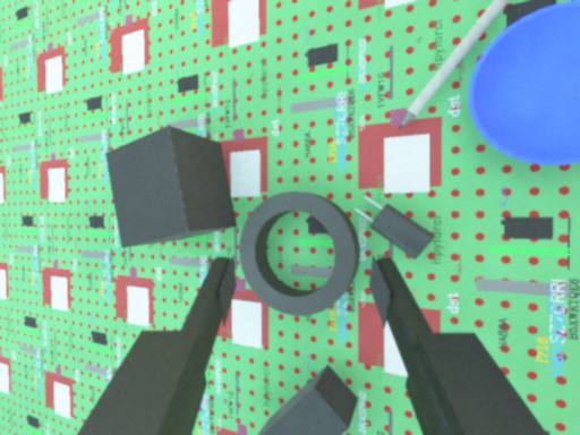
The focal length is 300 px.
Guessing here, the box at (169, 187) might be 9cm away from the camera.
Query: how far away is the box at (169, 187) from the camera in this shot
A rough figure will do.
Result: 25cm.
